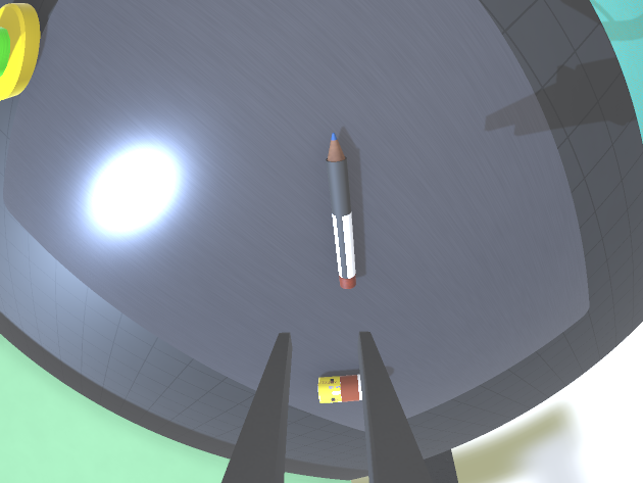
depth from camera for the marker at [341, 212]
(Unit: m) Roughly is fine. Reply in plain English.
Roughly 0.19m from the viewpoint.
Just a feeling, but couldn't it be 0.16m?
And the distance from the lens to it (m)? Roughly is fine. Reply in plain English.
Approximately 0.19m.
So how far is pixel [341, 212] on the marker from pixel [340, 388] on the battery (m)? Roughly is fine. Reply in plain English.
Somewhere around 0.22m.
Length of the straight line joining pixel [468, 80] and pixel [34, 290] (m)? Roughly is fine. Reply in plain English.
I get 0.55m.
